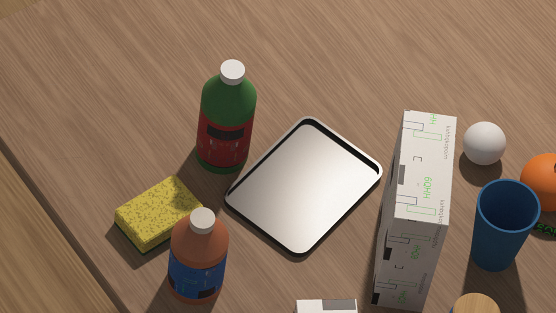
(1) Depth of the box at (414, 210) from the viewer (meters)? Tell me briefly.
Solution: It's about 2.43 m away.
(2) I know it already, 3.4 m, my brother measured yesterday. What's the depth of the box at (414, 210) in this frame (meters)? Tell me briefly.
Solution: 3.4 m from the camera.
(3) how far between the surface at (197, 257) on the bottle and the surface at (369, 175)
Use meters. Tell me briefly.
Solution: I get 0.45 m.
